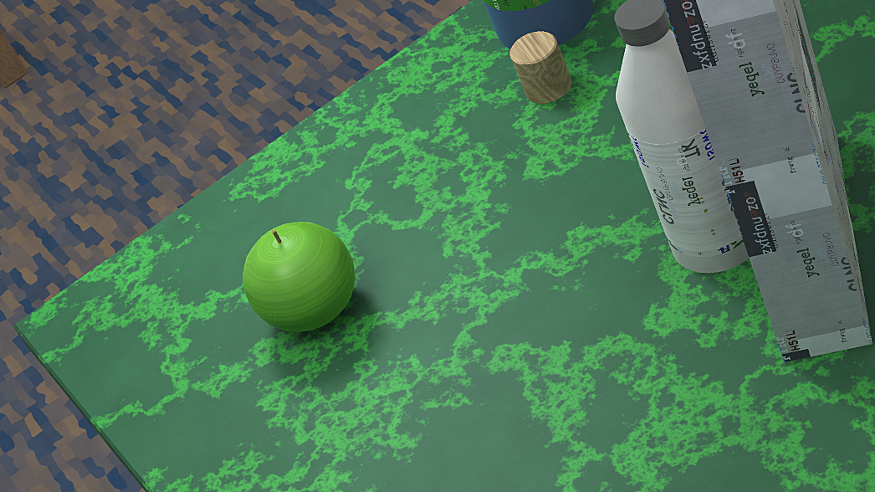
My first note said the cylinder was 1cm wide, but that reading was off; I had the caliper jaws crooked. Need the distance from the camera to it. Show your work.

Physical span ~ 3.3 cm
Edge pixels: (518, 76), (563, 58)
Span in the image = sqrt((563 - 518)**2 + (76 - 58)**2) = 48 px
Focal length ~ 2030 px
Distance from the camera = focal length * physical span / span in the image = 2030 * 3.3 / 48 = 139.6 cm
